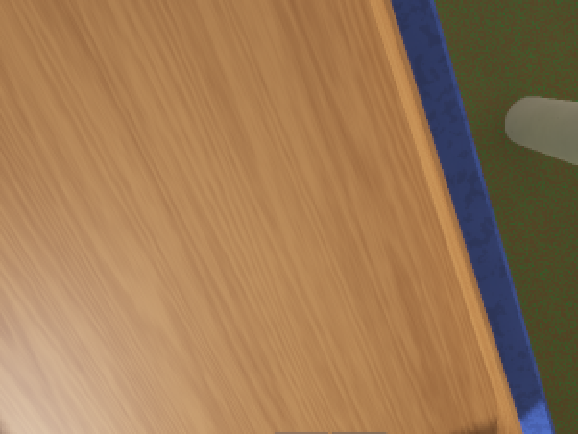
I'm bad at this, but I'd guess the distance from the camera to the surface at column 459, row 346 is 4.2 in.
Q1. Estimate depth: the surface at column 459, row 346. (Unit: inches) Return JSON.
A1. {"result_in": 10.1}

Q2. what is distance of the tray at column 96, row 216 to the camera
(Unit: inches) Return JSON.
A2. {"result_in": 9.7}

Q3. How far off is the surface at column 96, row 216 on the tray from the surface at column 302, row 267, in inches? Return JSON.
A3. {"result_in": 3.6}

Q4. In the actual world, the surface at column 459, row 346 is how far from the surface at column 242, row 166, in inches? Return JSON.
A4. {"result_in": 5}

